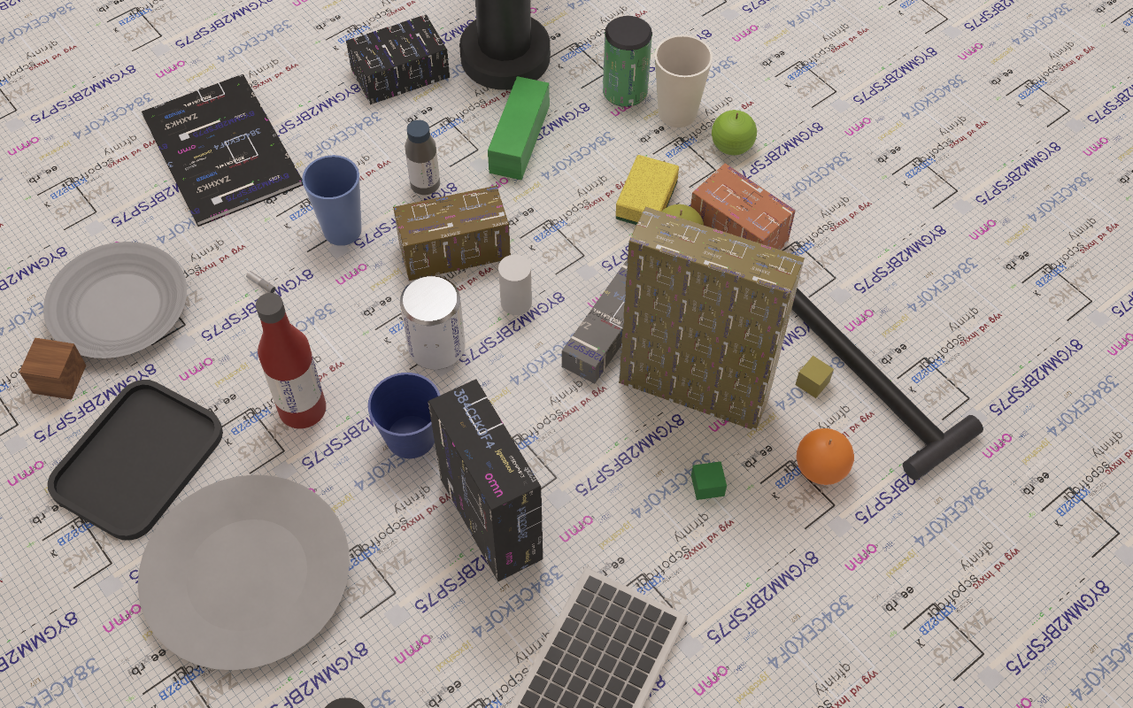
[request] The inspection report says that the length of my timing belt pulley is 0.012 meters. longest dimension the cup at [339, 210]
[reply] 0.12 meters.
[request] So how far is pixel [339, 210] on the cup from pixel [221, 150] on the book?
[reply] 0.26 meters.
